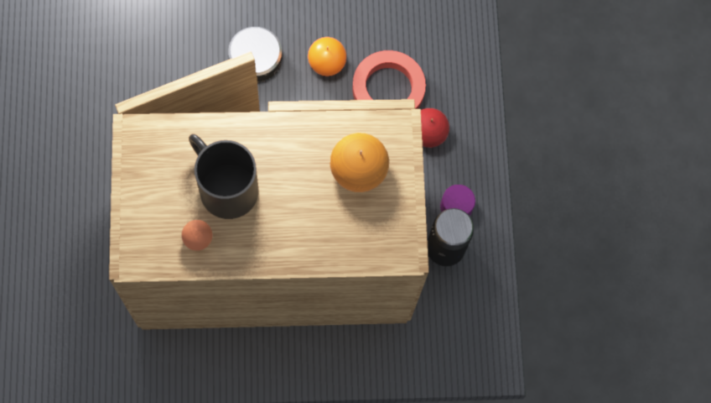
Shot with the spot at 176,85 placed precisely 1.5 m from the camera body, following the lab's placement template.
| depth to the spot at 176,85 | 1.5 m. |
